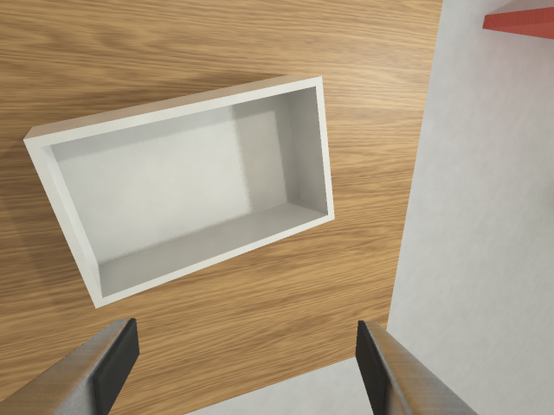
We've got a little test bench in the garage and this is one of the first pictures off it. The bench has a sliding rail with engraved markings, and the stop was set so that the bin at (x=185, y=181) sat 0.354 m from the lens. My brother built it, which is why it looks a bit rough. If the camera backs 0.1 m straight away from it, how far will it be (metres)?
0.454
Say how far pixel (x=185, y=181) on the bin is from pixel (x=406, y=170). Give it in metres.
0.28
